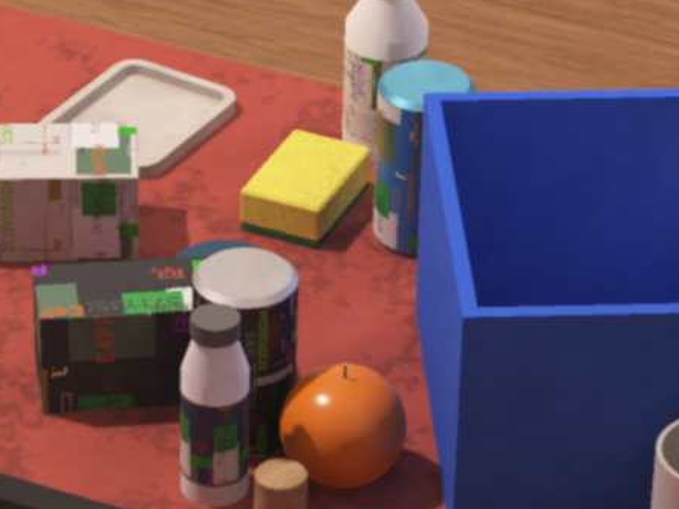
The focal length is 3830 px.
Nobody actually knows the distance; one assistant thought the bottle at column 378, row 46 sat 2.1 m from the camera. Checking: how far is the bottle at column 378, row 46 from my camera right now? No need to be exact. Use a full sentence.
Relative to the camera, the bottle at column 378, row 46 sits at a depth of 2.7 m.
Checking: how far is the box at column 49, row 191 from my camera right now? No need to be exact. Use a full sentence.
The distance between the lens and the box at column 49, row 191 is 2.6 m.
